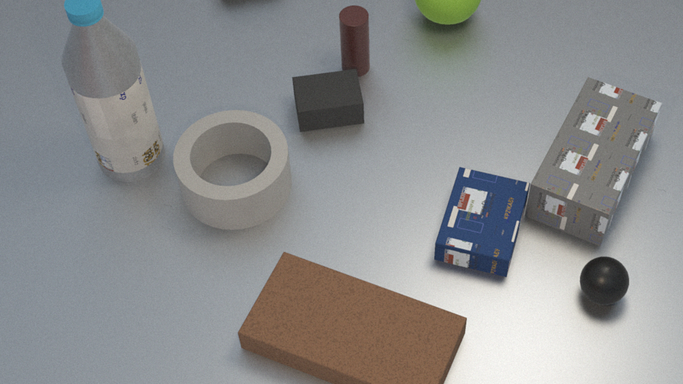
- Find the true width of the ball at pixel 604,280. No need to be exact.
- about 4 cm
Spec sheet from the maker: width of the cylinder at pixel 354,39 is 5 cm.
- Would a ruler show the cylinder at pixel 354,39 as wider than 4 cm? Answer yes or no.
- yes
